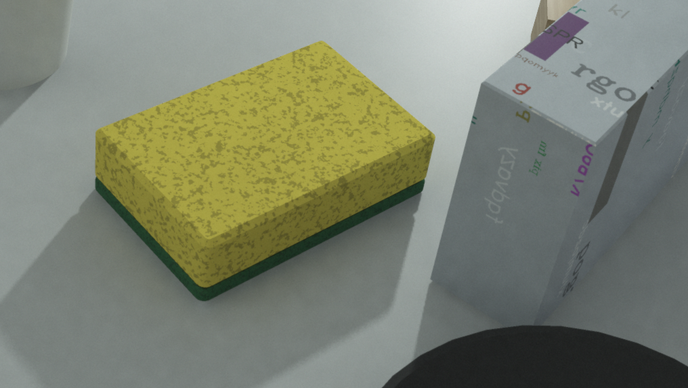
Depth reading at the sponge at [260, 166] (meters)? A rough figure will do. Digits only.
0.45
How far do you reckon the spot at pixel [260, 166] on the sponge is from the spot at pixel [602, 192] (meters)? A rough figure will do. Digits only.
0.12
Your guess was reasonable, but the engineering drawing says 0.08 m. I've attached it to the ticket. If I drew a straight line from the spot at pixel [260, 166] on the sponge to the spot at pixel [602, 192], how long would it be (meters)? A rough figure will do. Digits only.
0.08
